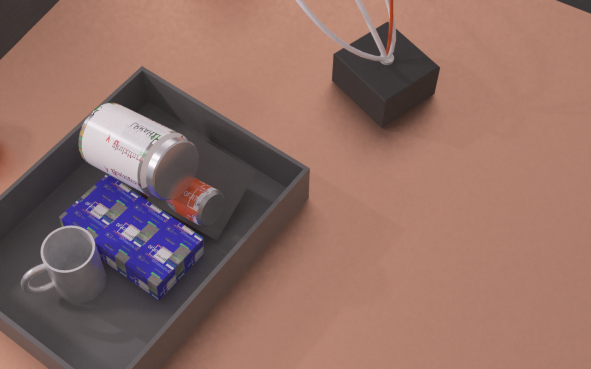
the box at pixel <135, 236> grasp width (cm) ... 9.9
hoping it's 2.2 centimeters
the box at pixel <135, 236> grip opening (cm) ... 9.9
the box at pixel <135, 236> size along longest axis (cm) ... 17.8
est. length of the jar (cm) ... 16.1
